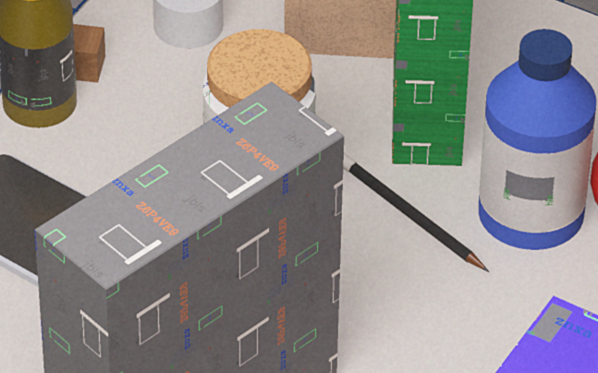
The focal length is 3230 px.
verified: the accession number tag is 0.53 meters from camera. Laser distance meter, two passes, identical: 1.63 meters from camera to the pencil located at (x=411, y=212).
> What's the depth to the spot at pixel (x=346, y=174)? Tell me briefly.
The spot at pixel (x=346, y=174) sits 1.66 meters from the camera.
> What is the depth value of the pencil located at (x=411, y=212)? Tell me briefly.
The range from the camera to the pencil located at (x=411, y=212) is 1.63 meters.
